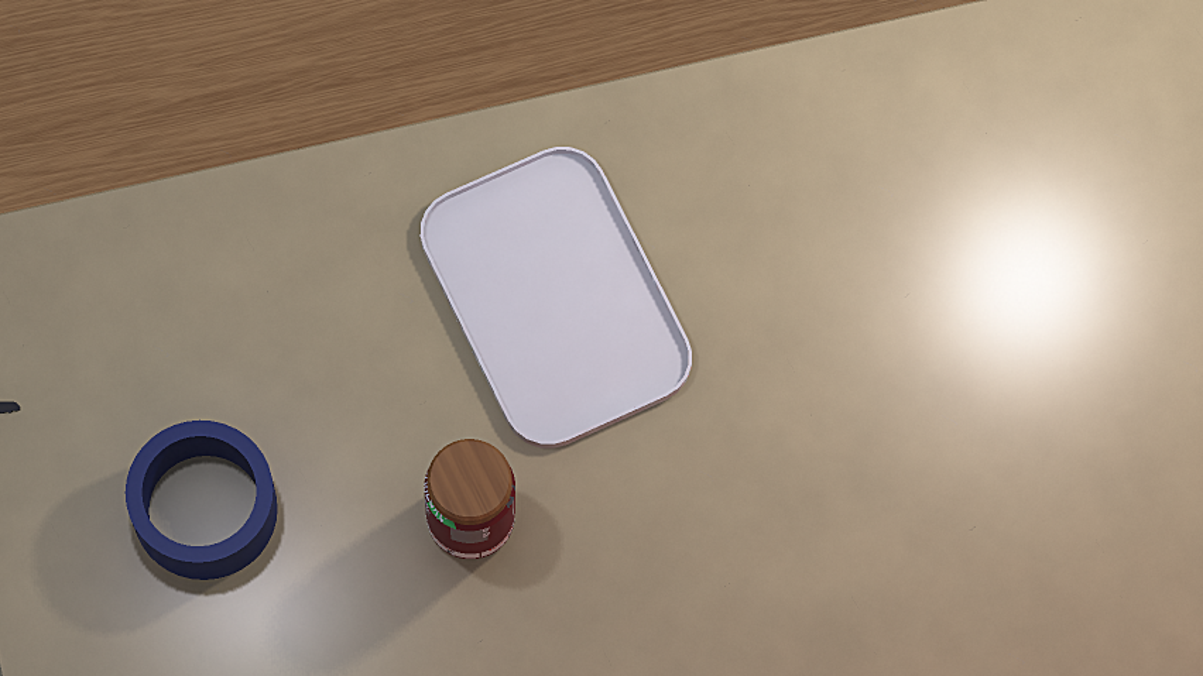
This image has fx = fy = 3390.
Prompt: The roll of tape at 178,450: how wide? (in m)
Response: 0.1 m.

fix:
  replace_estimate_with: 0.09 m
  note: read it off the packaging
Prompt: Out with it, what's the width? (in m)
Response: 0.09 m.

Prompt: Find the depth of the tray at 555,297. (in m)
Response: 2.19 m.

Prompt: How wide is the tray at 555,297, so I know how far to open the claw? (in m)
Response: 0.13 m.

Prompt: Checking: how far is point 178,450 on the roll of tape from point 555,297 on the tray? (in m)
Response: 0.26 m.

